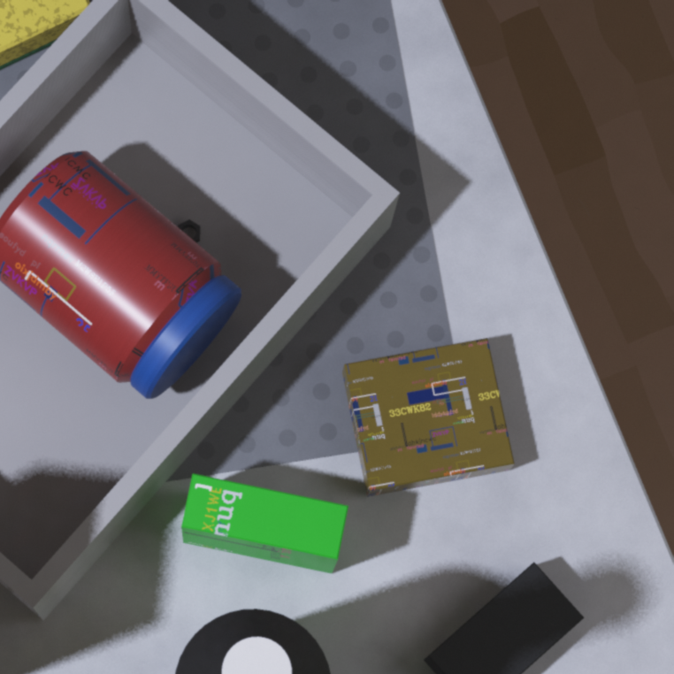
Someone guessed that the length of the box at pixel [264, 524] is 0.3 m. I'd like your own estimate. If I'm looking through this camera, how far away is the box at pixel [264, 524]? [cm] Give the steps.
Physical size ≈ 8.4 cm
Opposite edges: (186, 507), (341, 540)
Size in pixels = √((341 - 186)² + (540 - 507)²) = 158 px
Focal length ≈ 2400 px
Distance = focal length · physical size / size in pixels = 2400 · 8.4 / 158 = 127.6 cm
